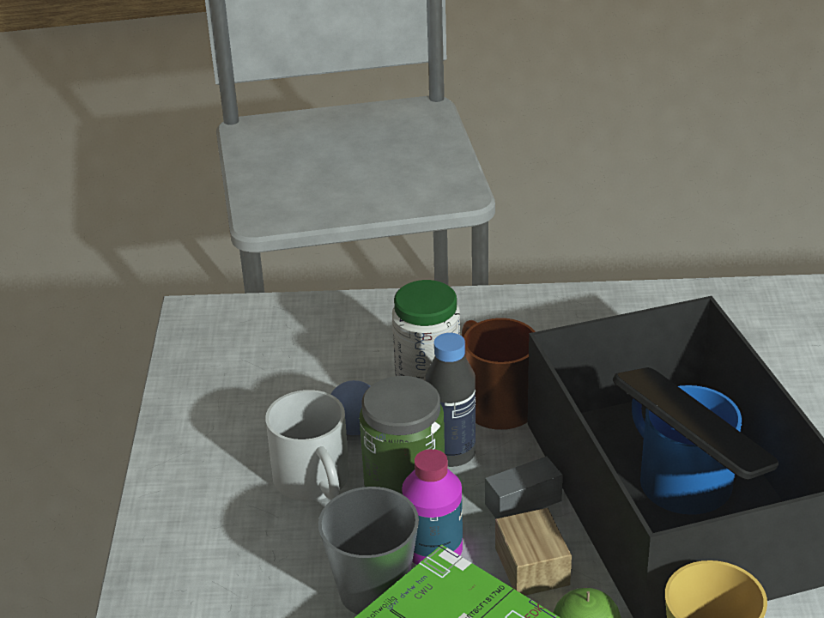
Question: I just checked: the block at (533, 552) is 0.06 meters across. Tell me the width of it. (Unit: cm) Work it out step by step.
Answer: True size = 6.0 cm (as stated)
No estimate is needed, so the answer is 6.0 cm.
